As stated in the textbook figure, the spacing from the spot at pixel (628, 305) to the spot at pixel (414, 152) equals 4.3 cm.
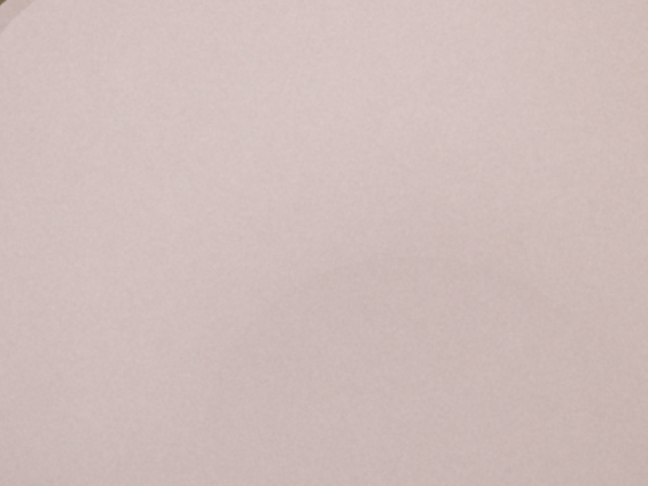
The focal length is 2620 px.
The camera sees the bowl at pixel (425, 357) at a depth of 41.9 cm.
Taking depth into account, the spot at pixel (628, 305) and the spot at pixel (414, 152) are 4.3 cm apart.
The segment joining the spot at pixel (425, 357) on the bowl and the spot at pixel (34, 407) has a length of 6.5 cm.
